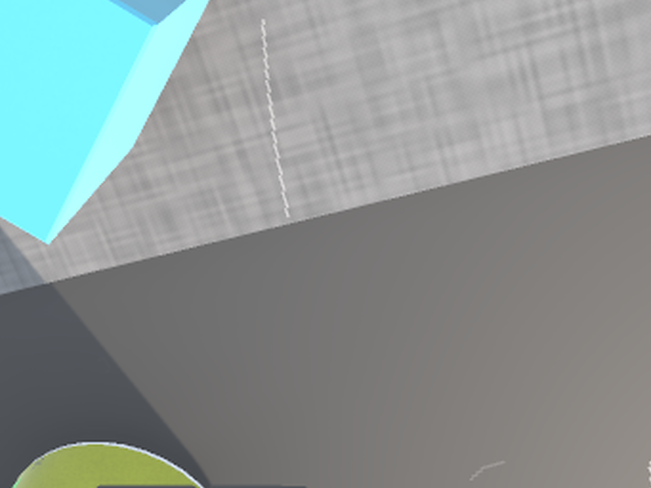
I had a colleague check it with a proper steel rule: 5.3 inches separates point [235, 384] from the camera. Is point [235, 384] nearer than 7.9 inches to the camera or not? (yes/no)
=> Yes.
